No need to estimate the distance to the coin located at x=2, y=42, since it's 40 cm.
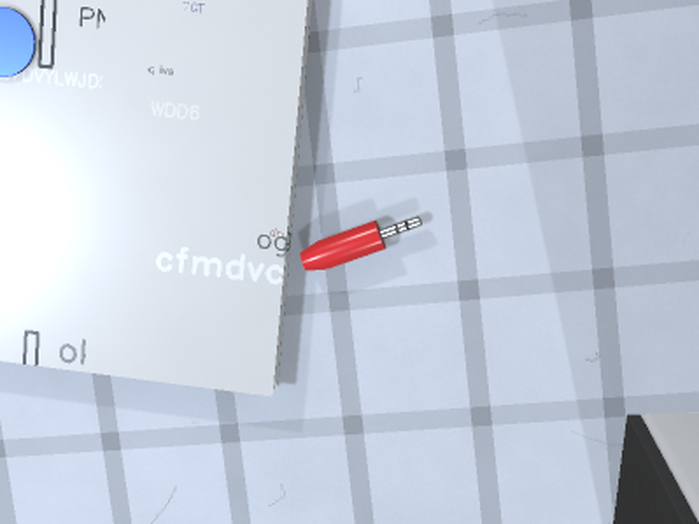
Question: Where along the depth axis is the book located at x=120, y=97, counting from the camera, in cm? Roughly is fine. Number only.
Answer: 40

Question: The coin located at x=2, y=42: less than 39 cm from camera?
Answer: no

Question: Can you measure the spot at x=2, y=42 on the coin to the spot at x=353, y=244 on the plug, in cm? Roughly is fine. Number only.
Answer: 14

